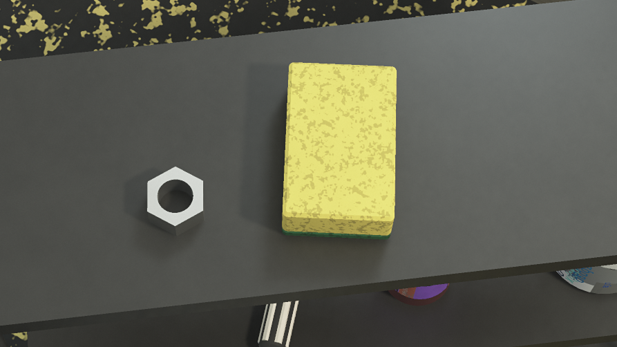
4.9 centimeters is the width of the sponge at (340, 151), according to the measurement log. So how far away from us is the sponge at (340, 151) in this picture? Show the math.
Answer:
Physical size = 4.9 cm (given)
Edges: (285, 148), (394, 153)
Size in pixels = √((394 - 285)² + (153 - 148)²) = 109 px
Focal length ≈ 1530 px
Depth = focal length × physical size / size in pixels = 1530 × 4.9 / 109 = 68.8 cm
